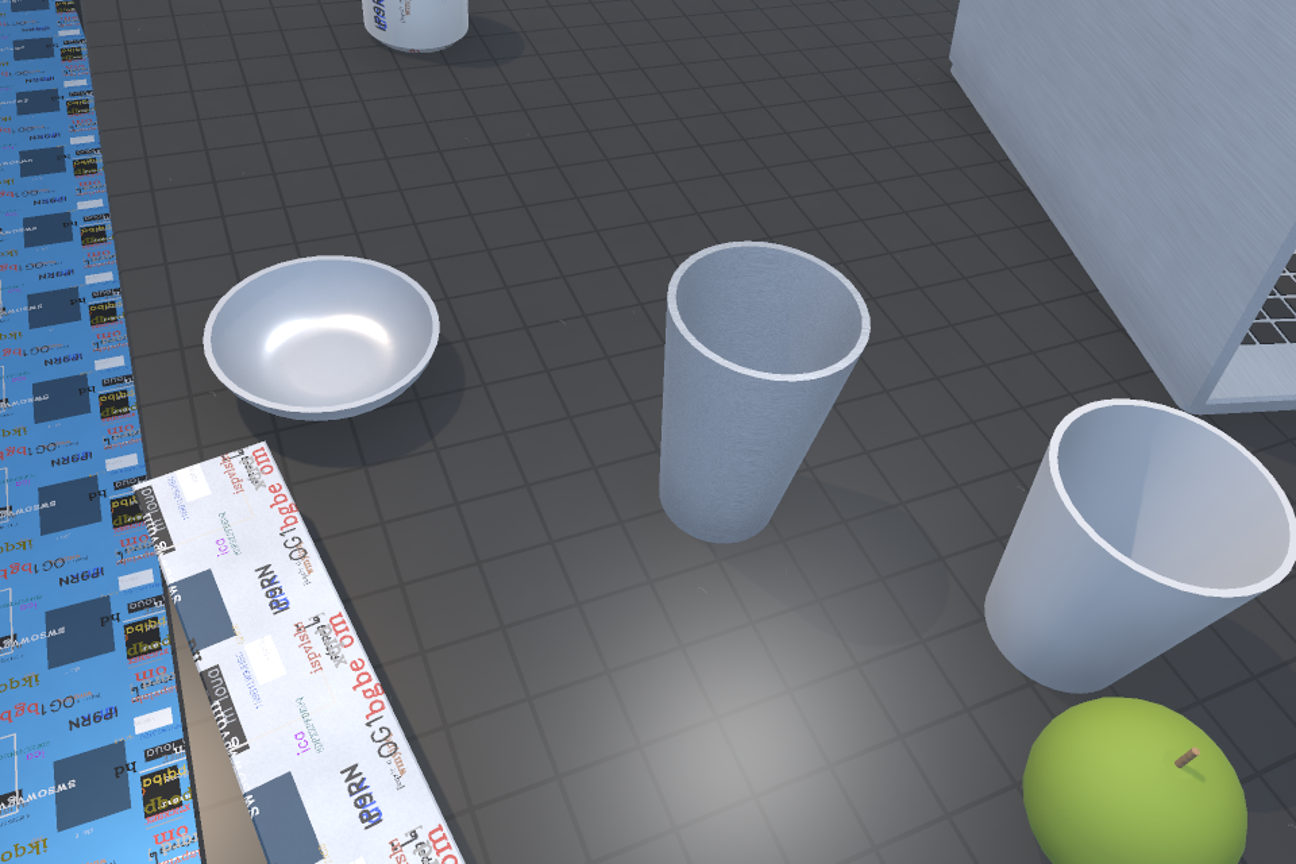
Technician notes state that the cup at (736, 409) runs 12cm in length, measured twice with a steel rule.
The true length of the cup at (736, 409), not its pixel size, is 12cm.
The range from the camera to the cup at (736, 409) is 34cm.
